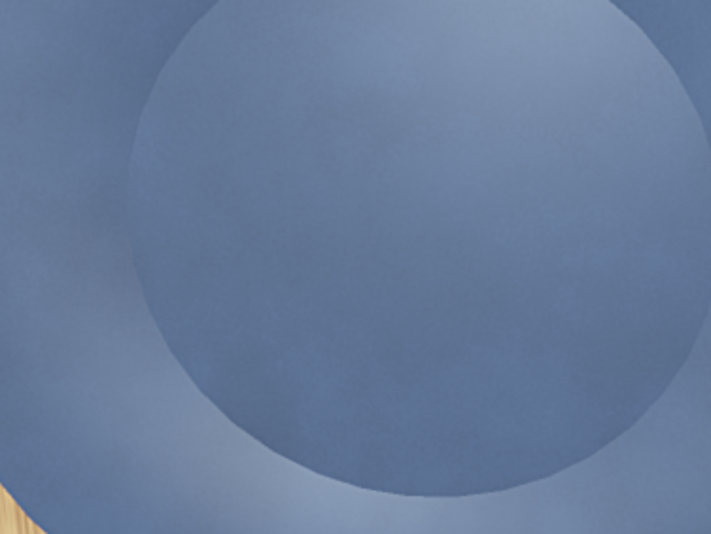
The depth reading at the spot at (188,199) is 27 centimetres.
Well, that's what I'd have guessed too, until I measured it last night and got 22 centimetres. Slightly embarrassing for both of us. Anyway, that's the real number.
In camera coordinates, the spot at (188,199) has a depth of 22 centimetres.
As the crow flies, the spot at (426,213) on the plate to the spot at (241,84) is 4 centimetres.
